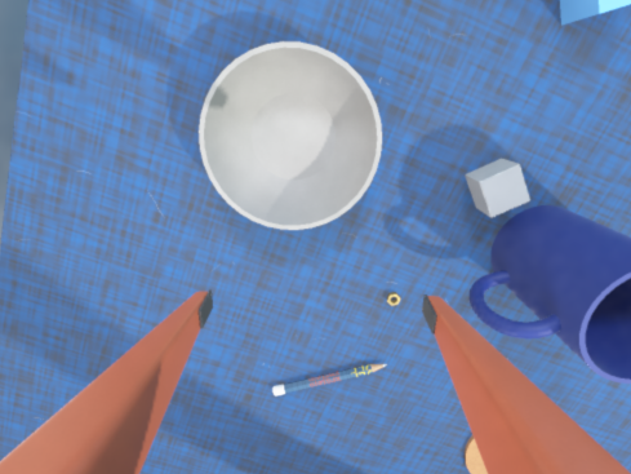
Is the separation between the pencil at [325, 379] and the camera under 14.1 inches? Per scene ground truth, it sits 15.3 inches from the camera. No.
